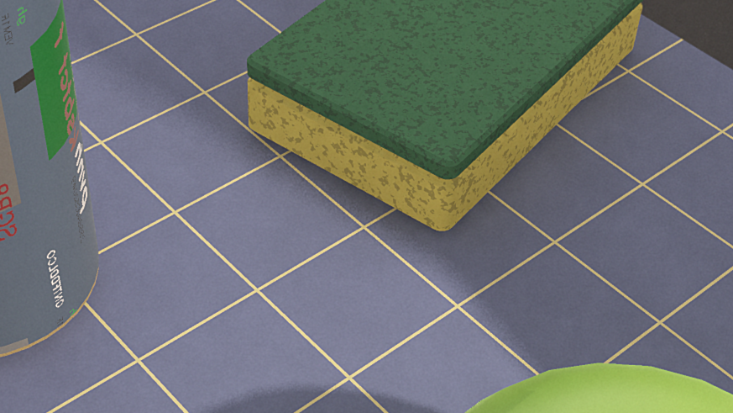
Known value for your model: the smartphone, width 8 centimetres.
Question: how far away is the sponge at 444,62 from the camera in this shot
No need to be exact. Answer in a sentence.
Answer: The camera sees the sponge at 444,62 at a depth of 33 centimetres.

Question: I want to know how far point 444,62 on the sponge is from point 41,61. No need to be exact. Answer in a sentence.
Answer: The direct distance between point 444,62 on the sponge and point 41,61 works out to 12 centimetres.

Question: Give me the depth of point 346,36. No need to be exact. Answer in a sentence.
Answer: Along the camera's viewing axis, point 346,36 is 33 centimetres out.

